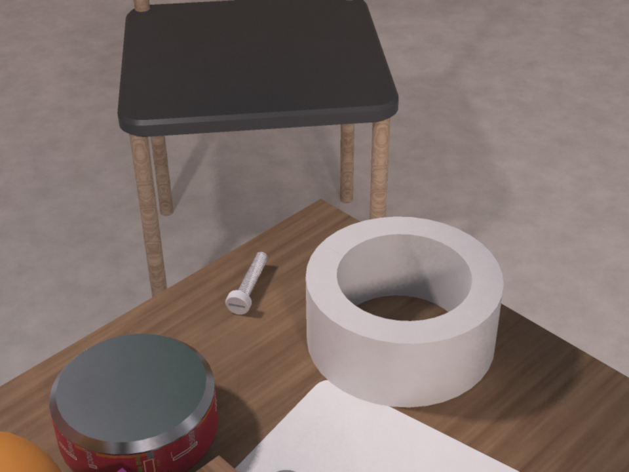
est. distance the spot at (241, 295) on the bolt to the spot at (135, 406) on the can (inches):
4.7
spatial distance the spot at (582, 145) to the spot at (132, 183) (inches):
40.1
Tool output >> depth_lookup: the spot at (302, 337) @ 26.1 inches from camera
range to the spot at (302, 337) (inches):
26.1
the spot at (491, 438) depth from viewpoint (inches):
23.4
